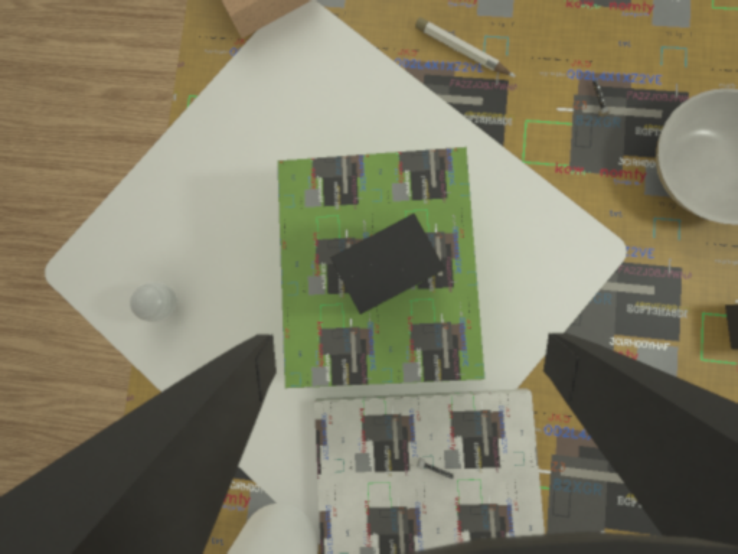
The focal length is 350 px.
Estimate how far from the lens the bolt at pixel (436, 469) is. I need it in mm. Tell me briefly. 319 mm from the camera.
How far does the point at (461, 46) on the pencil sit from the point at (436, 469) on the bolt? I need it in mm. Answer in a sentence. I get 420 mm.
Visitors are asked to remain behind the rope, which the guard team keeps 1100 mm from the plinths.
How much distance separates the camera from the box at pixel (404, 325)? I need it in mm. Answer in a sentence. The box at pixel (404, 325) sits about 279 mm away.
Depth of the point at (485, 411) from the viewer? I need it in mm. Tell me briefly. Depth: 327 mm.
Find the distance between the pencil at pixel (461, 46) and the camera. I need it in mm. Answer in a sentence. Its depth is about 359 mm.
